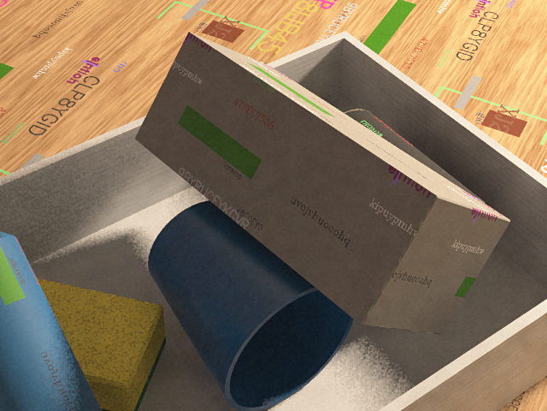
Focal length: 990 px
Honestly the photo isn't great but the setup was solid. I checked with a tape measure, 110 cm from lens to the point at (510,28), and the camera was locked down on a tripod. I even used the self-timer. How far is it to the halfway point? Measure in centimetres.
55 cm.
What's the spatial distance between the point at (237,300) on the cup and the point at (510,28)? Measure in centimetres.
58.1 cm.
